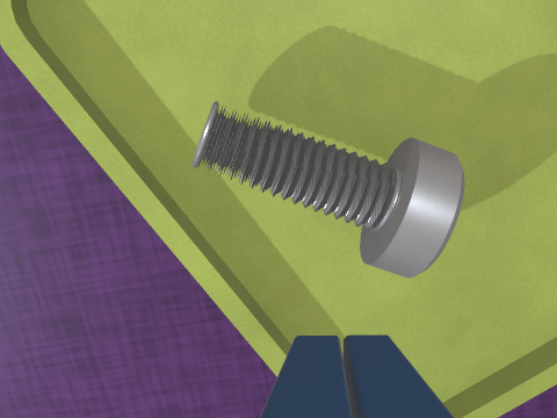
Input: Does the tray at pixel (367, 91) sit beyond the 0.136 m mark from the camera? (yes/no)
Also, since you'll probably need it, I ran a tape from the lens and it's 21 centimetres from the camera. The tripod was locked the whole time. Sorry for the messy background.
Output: Yes
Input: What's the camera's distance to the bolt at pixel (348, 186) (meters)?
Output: 0.189 m
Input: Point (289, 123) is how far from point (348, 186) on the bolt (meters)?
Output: 0.037 m
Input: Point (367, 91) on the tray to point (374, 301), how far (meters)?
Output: 0.079 m
